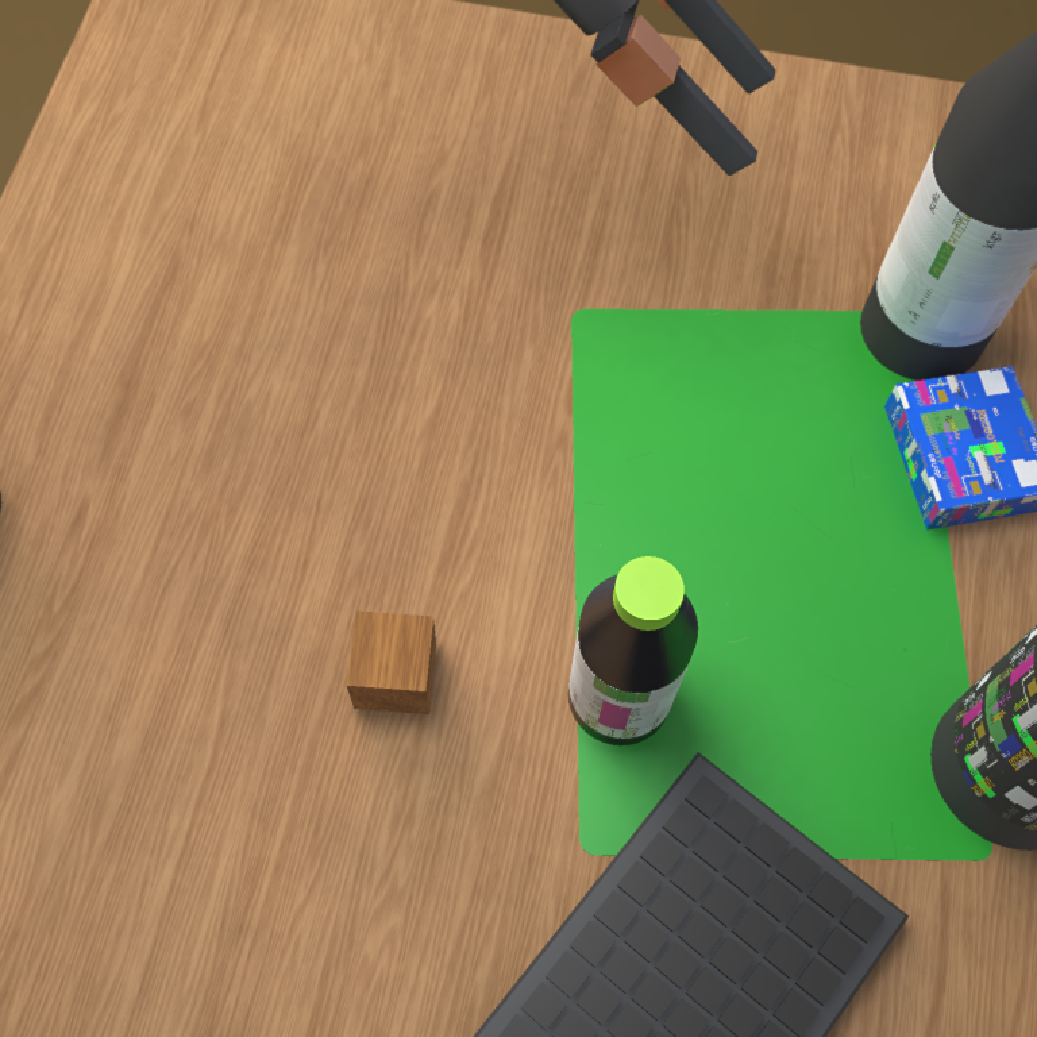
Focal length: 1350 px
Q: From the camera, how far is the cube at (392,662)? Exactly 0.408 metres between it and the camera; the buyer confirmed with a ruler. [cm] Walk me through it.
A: Distance ≈ 40.8 cm (given)
There's nothing to calculate: the depth is 40.8 cm.
